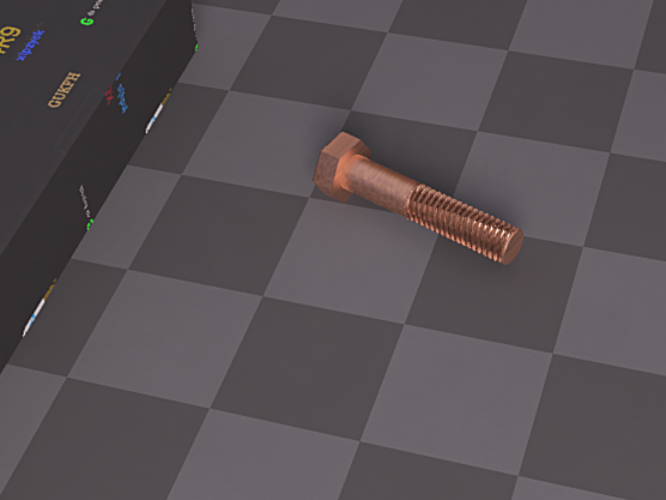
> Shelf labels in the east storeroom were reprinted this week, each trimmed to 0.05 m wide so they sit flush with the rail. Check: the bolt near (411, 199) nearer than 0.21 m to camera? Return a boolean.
False
